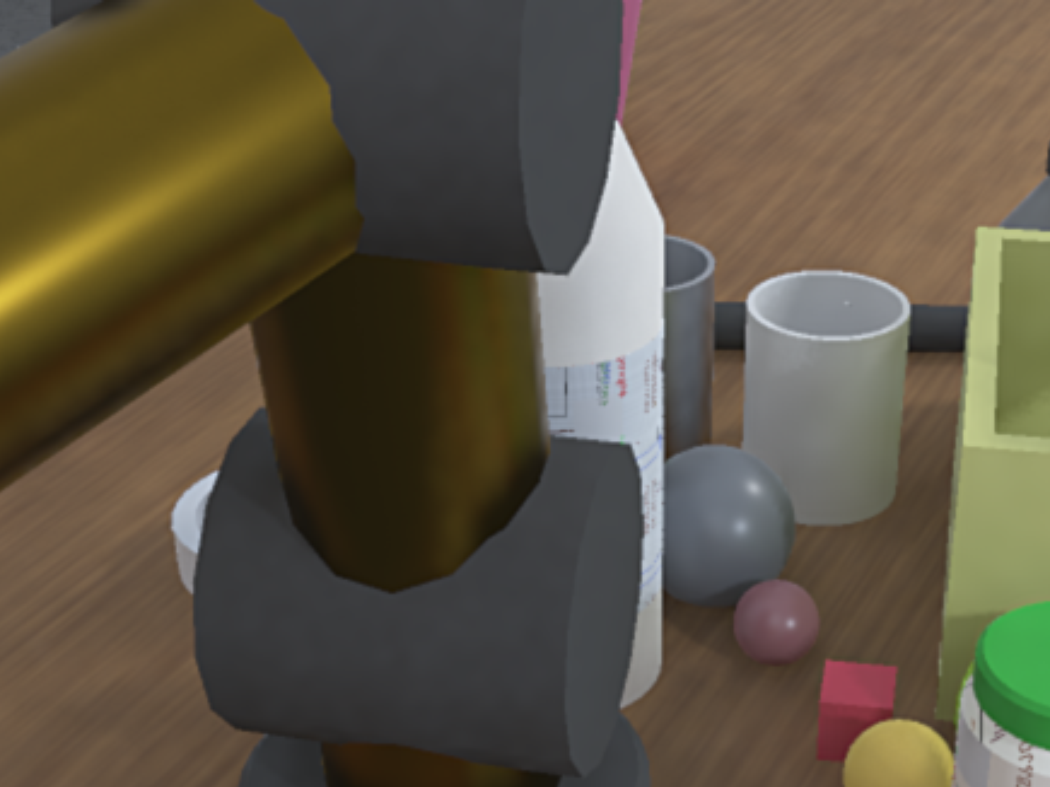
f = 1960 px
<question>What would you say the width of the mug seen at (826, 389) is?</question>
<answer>2.7 inches</answer>
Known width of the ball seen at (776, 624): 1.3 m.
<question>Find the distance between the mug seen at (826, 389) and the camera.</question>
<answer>32.9 inches</answer>
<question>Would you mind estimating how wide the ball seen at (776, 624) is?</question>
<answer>About 1.3 inches, going by the photo. Is 1.3 m a typo?</answer>
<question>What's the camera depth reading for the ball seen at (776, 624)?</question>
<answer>29.9 inches</answer>
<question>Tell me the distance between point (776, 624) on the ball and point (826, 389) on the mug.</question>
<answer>5 inches</answer>
